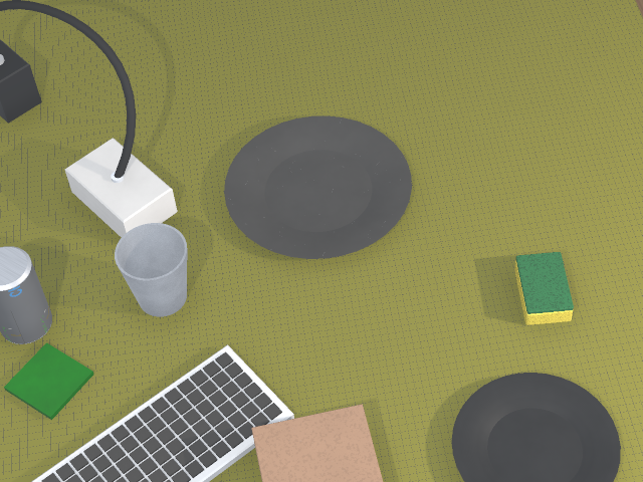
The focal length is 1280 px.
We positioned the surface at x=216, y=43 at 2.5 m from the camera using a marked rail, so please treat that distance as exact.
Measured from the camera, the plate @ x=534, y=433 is 1.9 m away.
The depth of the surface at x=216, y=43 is 2.5 m.
